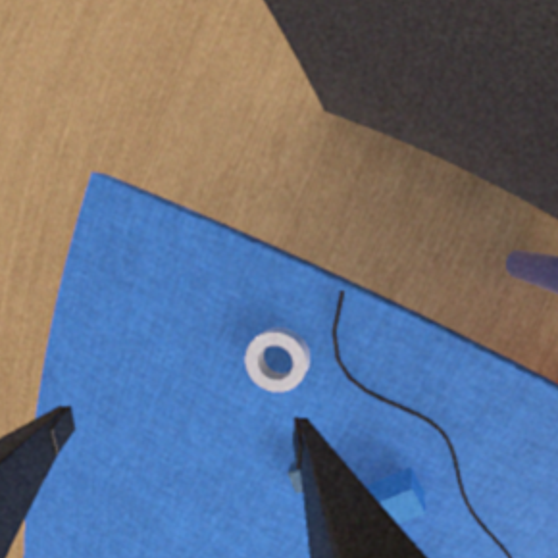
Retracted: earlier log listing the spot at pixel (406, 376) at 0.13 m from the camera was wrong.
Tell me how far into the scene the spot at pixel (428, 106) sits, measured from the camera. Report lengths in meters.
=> 0.78 m
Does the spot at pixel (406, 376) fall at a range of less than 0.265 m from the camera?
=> No
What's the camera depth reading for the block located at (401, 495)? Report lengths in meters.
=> 0.317 m
